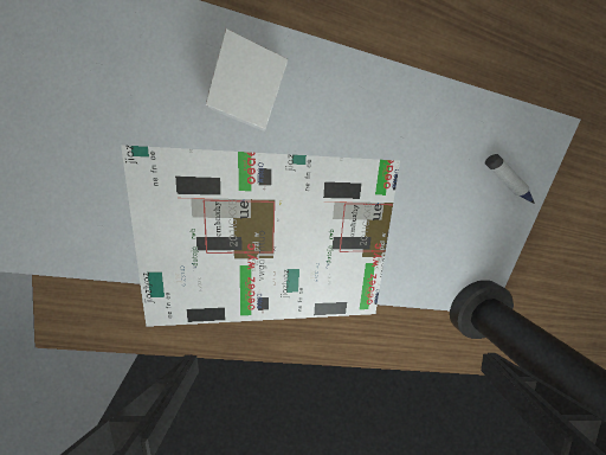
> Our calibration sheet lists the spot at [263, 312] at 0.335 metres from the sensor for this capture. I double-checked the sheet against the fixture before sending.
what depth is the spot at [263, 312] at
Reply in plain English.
Seen from the camera, the spot at [263, 312] lies at a depth of 0.335 metres.
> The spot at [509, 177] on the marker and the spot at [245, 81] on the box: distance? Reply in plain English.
Going straight from the spot at [509, 177] on the marker to the spot at [245, 81] on the box covers 0.324 metres.
